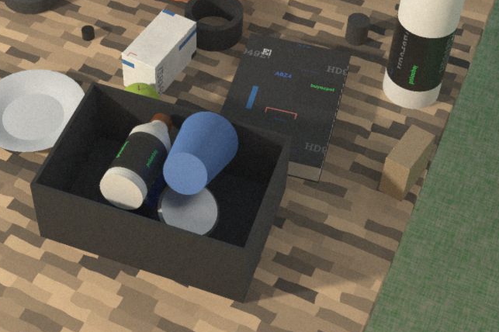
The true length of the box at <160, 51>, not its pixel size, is 0.14 m.
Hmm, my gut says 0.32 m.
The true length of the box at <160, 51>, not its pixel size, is 0.14 m.
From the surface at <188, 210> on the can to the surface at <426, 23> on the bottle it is 0.44 m.
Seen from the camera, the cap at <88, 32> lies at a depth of 1.57 m.
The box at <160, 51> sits 1.45 m from the camera.
